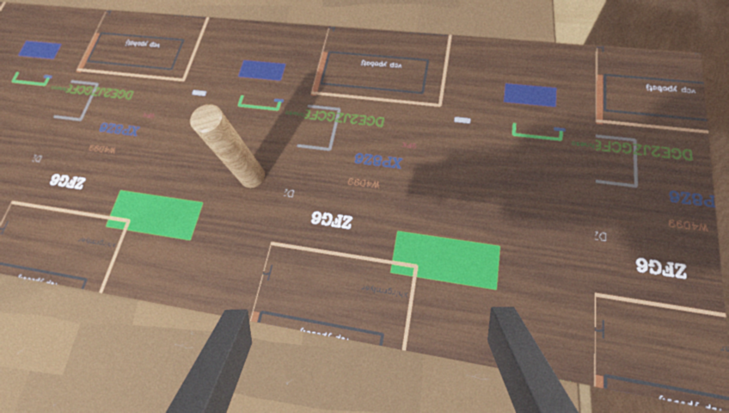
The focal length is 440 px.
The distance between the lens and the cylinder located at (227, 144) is 0.256 metres.
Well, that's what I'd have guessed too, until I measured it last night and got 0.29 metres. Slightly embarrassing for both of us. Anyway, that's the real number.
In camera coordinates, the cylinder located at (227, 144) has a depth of 0.29 metres.
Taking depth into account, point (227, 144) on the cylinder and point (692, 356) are 0.327 metres apart.
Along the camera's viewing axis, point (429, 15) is 0.398 metres out.
